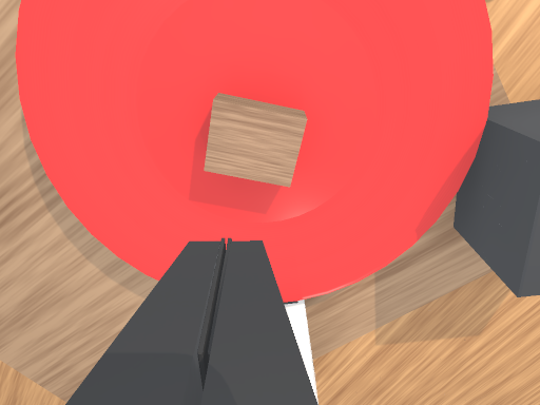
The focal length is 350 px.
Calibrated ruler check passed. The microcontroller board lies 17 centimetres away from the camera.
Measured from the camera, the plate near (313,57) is 17.7 centimetres away.
